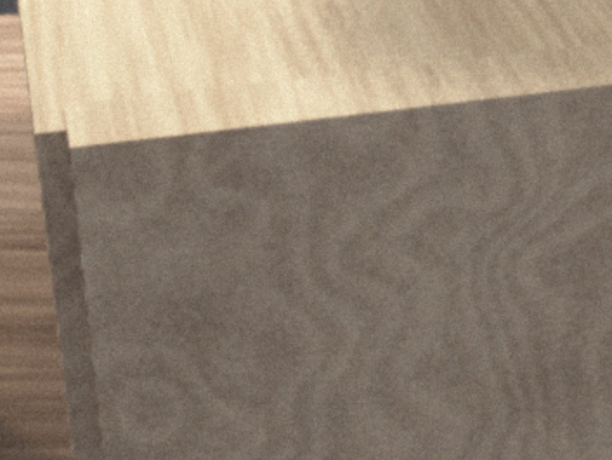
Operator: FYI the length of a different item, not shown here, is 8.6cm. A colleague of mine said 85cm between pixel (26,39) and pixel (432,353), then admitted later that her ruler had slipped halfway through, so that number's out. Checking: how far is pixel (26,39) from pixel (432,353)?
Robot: 6.1cm.
